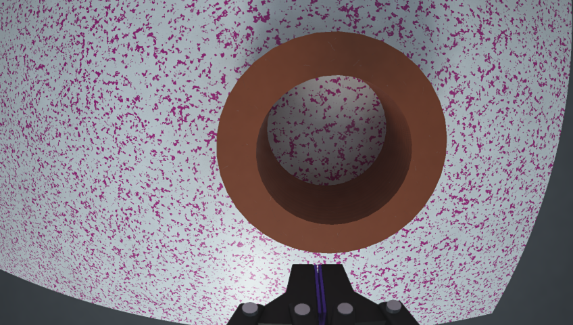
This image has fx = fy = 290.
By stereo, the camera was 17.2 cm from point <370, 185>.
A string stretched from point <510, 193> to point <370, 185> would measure 13.5 cm.
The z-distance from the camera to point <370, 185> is 17.2 cm.
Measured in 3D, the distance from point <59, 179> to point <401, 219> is 27.1 cm.
